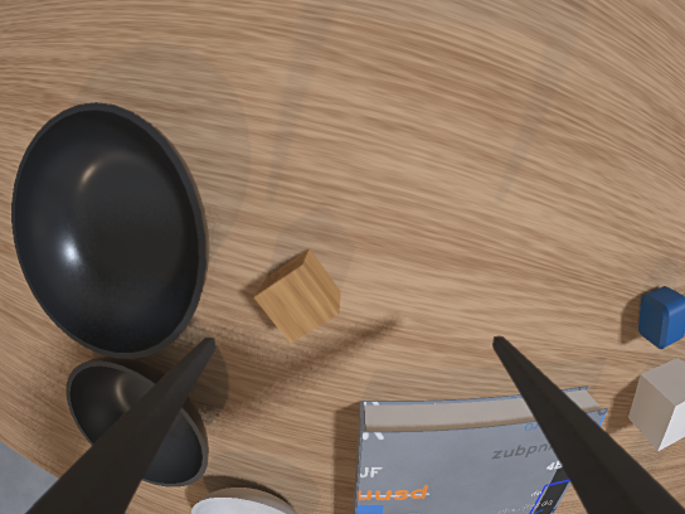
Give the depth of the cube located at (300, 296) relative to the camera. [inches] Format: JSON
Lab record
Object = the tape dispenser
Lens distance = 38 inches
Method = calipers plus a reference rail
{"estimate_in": 6}
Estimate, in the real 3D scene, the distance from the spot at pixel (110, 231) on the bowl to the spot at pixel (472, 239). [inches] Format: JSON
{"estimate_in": 7}
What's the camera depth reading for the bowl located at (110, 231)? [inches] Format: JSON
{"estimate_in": 6}
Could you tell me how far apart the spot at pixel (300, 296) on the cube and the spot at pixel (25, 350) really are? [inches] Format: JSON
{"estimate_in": 9}
